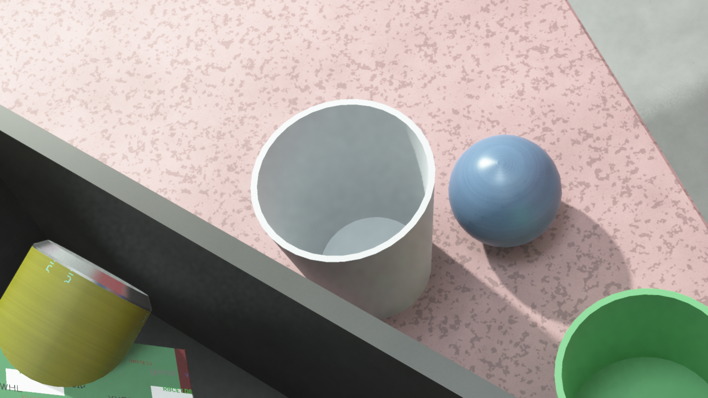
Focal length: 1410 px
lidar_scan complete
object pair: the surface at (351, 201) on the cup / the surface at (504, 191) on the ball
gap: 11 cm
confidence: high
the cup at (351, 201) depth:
90 cm.
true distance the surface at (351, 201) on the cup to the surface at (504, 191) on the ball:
11 cm.
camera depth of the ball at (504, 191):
84 cm.
